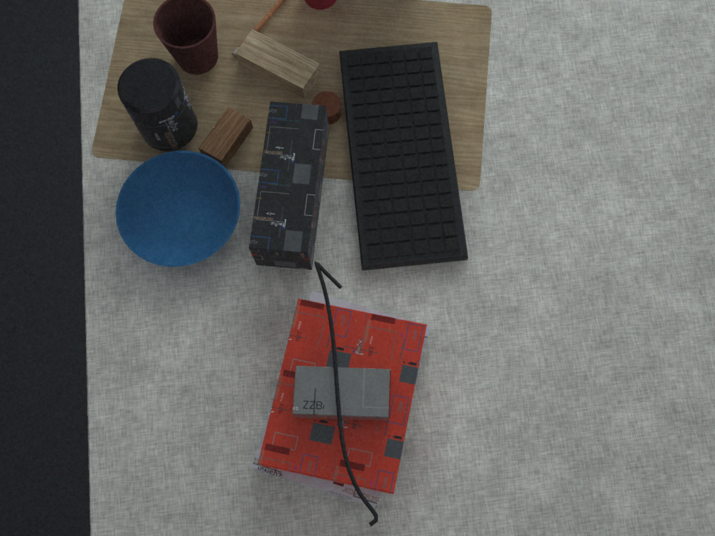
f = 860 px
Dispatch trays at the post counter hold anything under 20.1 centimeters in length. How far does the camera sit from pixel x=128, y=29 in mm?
1167

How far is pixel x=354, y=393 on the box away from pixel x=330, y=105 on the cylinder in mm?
382

